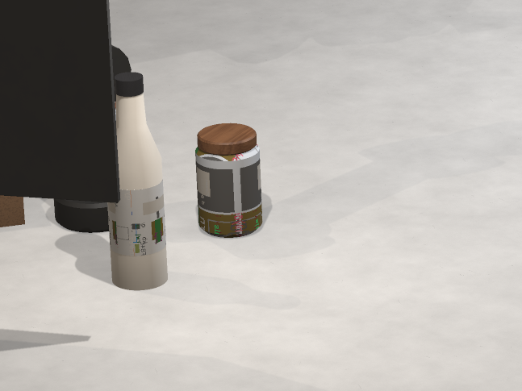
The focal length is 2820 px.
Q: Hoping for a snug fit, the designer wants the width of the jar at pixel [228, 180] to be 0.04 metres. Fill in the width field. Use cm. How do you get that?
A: Distance from the camera ≈ 310.4 cm
Endpoints: (197, 182), (260, 179)
Span in the image = sqrt((260 - 197)^2 + (182 - 179)^2) = 63 px
Actual span = distance from the camera * span in the image / focal length = 310.4 * 63 / 2820 = 6.9 cm
